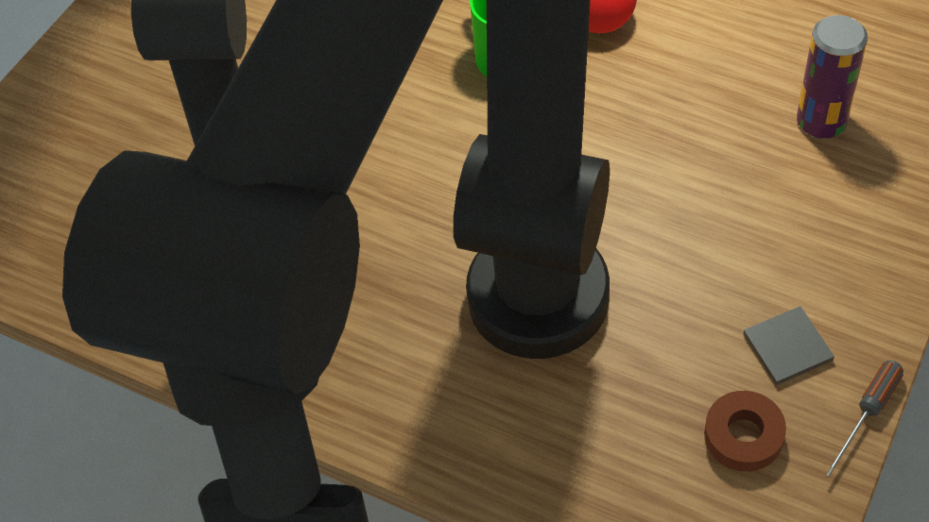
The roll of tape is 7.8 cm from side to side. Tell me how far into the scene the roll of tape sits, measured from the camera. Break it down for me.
Actual size = 7.8 cm (your figure)
Edges: (706, 421), (784, 440)
Apparent size = sqrt((784 - 706)^2 + (440 - 421)^2) = 80 px
Focal length: about 1360 px
Depth = focal length * actual size / apparent size = 1360 * 7.8 / 80 = 132.6 cm
